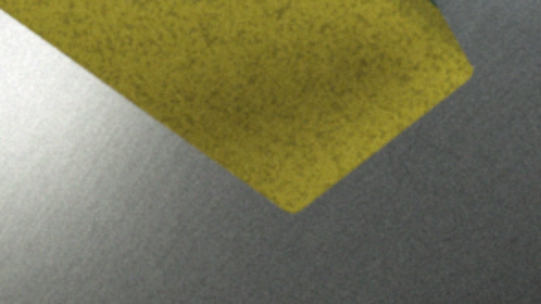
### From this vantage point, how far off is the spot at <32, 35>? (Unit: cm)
19.8 cm.

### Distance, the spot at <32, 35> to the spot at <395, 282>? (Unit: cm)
16.6 cm.

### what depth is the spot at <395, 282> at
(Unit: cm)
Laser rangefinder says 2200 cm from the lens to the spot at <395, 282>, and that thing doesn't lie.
It looks closer to 27 cm, so I'd double-check that 2200 cm.

